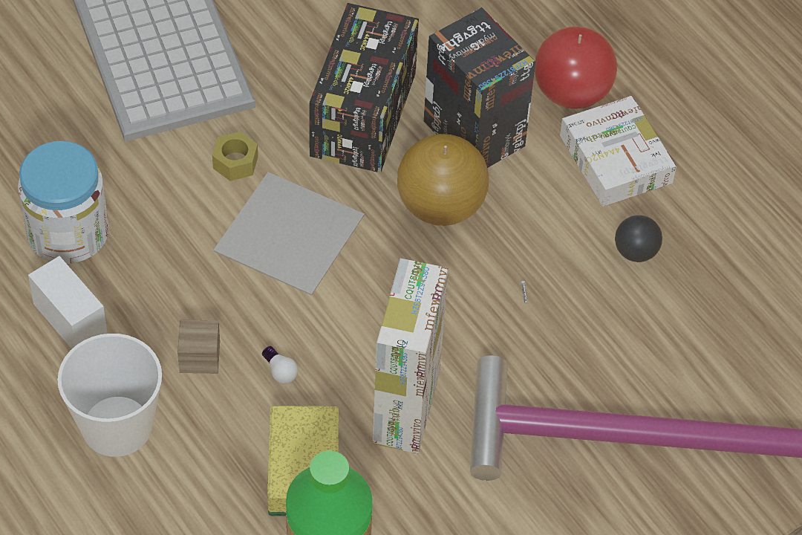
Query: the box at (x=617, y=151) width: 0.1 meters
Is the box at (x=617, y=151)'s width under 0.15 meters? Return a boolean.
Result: true
